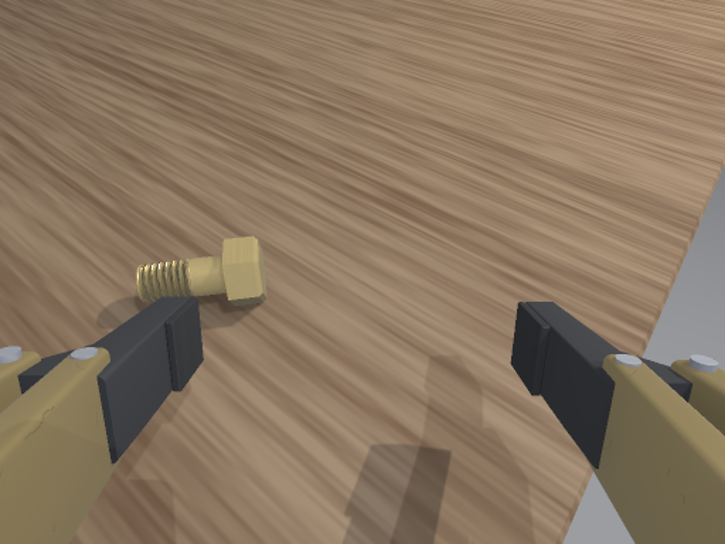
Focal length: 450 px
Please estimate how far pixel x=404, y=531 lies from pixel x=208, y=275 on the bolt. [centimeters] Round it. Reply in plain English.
Looks like 11 centimeters.
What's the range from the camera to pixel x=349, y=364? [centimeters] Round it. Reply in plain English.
Close to 17 centimeters.
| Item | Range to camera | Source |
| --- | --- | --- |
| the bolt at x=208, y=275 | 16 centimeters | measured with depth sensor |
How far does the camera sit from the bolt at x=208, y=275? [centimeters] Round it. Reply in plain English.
Using the given value, 16 centimeters.
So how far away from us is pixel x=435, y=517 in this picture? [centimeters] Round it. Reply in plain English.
The depth is 12 centimeters.
